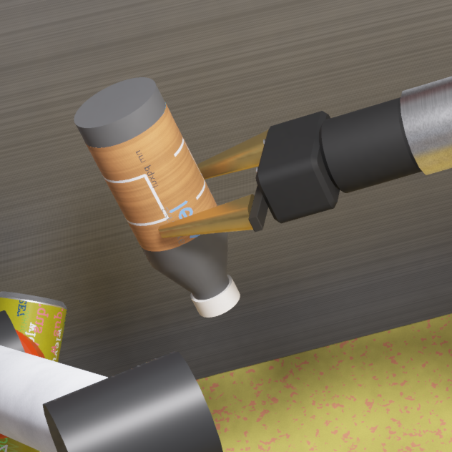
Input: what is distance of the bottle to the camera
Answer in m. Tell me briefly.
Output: About 1.28 metres from the camera.
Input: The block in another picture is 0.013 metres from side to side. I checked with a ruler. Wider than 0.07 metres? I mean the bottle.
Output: no
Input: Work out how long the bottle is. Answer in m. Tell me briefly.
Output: Estimated 0.17 metres.
